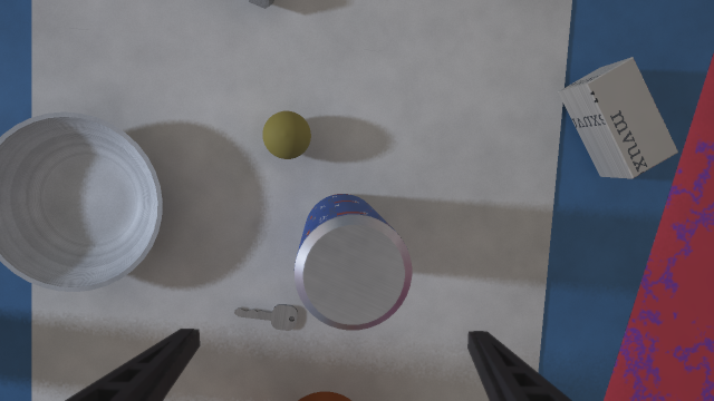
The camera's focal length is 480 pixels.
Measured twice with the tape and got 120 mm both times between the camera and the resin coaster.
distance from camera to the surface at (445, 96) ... 341 mm.
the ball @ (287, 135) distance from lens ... 304 mm.
